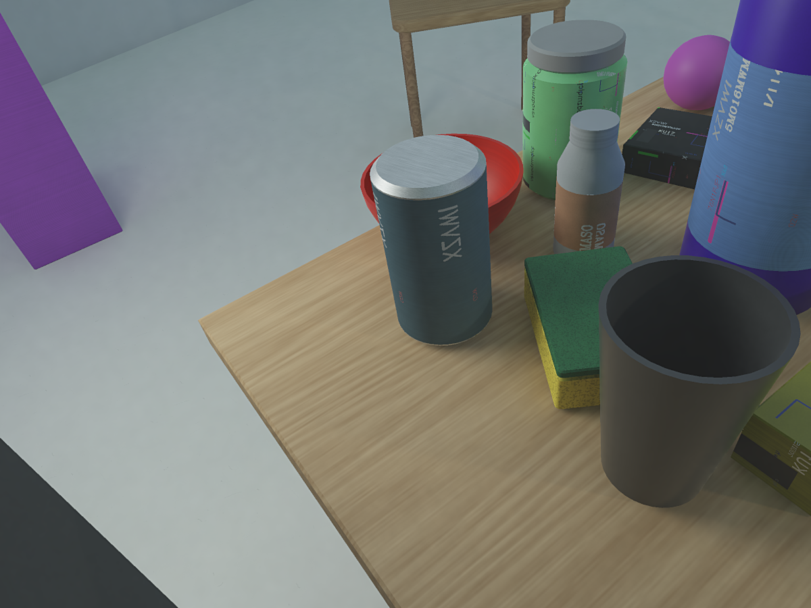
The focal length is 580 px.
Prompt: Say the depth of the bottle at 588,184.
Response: Approximately 0.38 meters

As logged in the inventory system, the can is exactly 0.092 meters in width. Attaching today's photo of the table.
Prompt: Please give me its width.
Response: 0.092 meters

